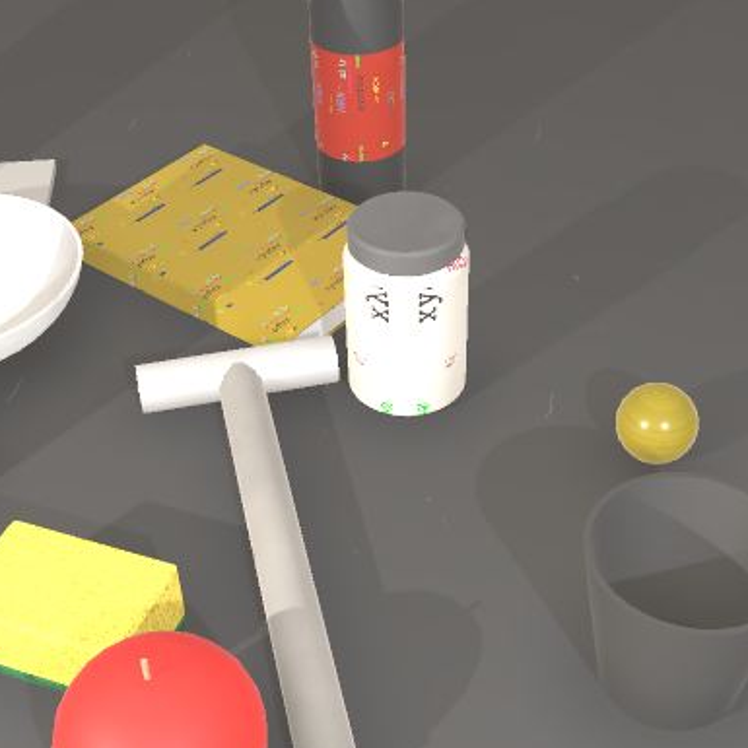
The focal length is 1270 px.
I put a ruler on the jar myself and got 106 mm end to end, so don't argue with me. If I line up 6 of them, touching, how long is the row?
636 mm.
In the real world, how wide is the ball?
36 mm.
